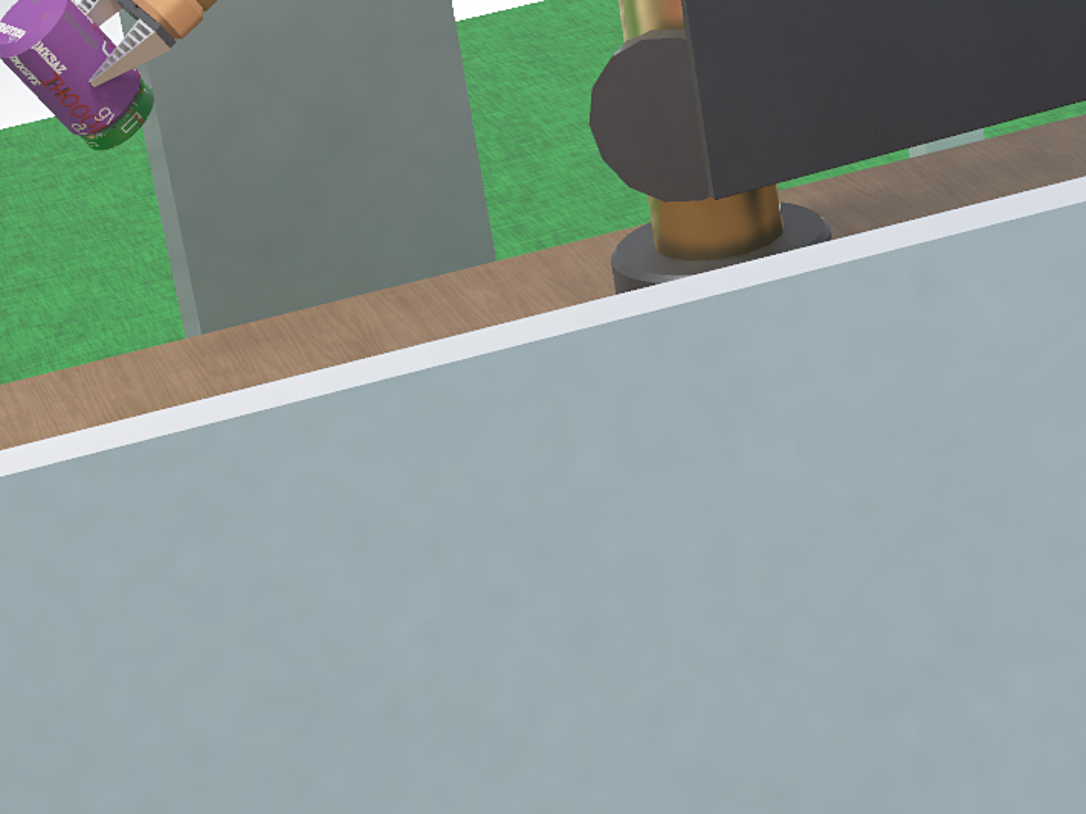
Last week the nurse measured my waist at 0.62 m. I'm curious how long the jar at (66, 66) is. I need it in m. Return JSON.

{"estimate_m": 0.11}

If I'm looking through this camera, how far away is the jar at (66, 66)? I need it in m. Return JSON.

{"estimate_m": 2.33}

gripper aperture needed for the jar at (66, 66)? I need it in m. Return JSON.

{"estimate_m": 0.06}

